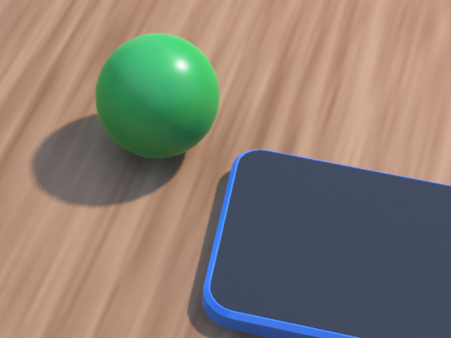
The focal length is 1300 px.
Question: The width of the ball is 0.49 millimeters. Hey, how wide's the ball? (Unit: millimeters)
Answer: 0.49 millimeters can't be right. It looks like about 42 millimeters.

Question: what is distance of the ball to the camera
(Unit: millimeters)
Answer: Around 425 millimeters.

